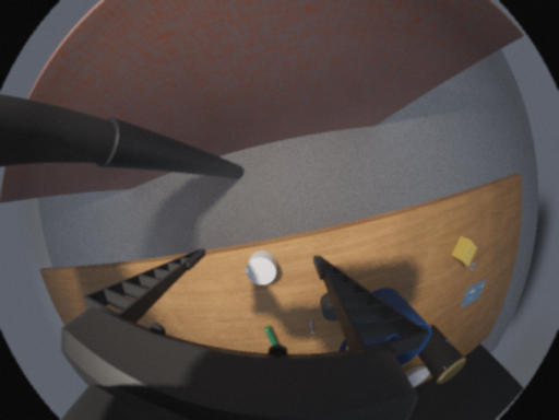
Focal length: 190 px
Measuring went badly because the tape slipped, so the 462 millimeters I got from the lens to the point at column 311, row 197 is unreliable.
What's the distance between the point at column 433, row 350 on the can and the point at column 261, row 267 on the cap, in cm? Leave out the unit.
34.8
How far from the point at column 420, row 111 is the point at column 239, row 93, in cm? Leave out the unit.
140
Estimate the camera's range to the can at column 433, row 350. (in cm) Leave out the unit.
18.5
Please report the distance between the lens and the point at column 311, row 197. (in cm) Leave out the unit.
114.6
